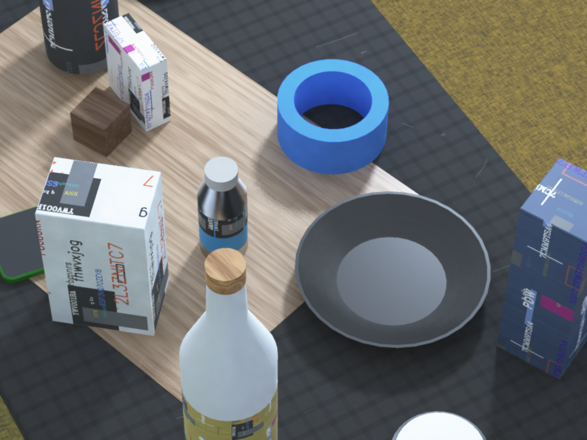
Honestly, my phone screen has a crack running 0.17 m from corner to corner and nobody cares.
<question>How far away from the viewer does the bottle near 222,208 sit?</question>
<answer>1.62 m.</answer>
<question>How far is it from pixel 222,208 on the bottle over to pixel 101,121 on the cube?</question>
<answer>0.19 m.</answer>
